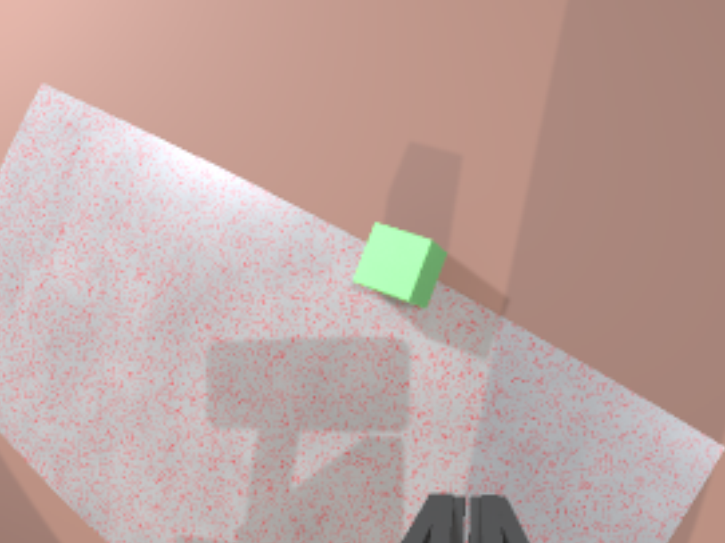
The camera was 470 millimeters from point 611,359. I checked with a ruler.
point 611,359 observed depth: 470 millimeters
